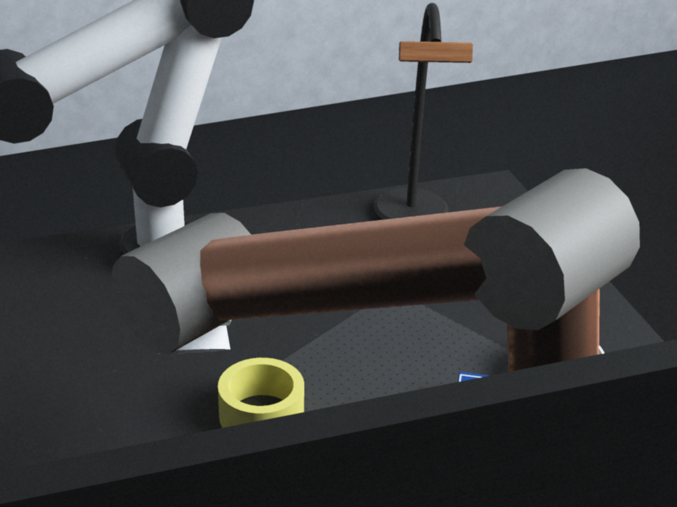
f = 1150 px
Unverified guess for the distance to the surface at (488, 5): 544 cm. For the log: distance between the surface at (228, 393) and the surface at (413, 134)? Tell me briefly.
Going straight from the surface at (228, 393) to the surface at (413, 134) covers 53.8 cm.
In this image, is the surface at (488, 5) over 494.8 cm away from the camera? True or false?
false
